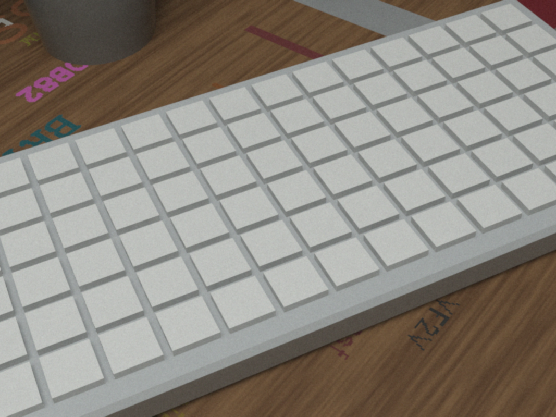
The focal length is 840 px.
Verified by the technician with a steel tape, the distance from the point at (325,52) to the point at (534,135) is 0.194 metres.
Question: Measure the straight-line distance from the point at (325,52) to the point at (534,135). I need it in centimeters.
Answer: Going straight from the point at (325,52) to the point at (534,135) covers 19.4 cm.

